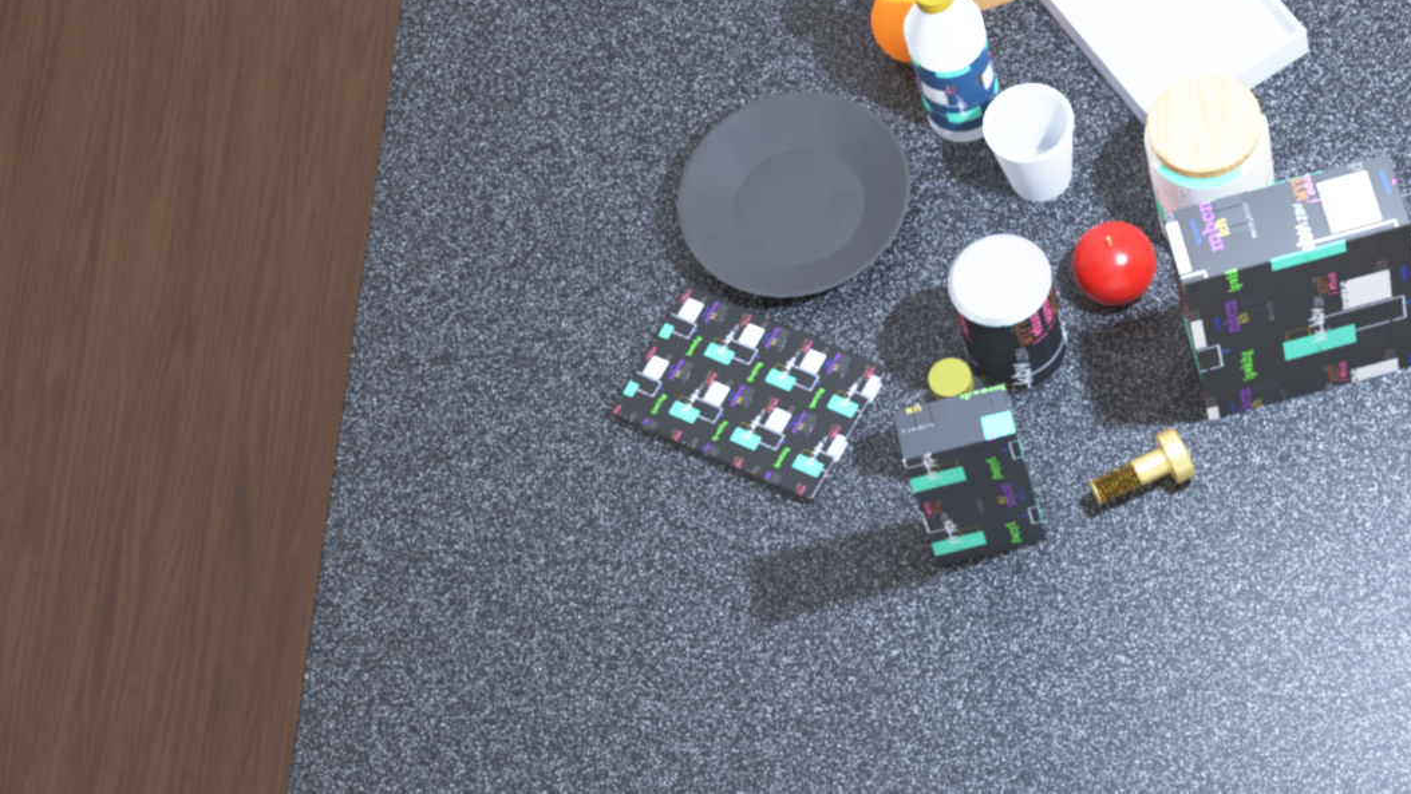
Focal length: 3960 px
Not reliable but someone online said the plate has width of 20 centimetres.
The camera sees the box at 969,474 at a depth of 272 centimetres.
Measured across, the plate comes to 18 centimetres.
